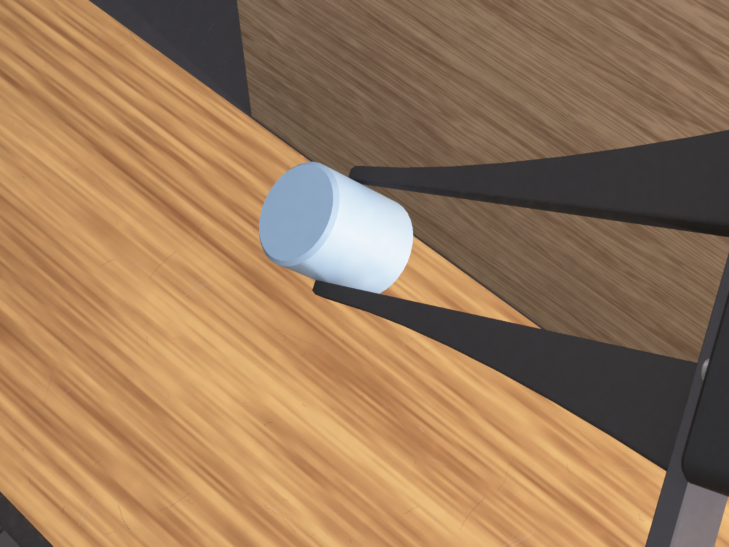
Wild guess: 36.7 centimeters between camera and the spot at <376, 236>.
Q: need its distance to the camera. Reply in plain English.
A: The z-distance from the camera to the spot at <376, 236> is 34.1 centimeters.
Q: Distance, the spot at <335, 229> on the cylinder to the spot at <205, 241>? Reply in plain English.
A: Straight-line distance, the spot at <335, 229> on the cylinder to the spot at <205, 241>: 26.6 centimeters.
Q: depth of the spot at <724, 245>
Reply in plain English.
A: The spot at <724, 245> sits 98.1 centimeters from the camera.
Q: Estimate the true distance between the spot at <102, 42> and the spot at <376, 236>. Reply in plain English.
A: The direct distance between the spot at <102, 42> and the spot at <376, 236> works out to 35.2 centimeters.
